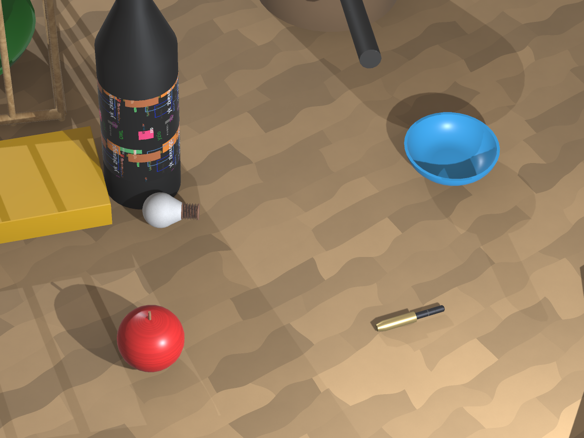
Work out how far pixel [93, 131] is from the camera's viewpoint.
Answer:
1.72 meters
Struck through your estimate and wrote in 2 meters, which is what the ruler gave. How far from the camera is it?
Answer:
2 meters
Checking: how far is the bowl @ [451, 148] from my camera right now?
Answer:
1.99 meters
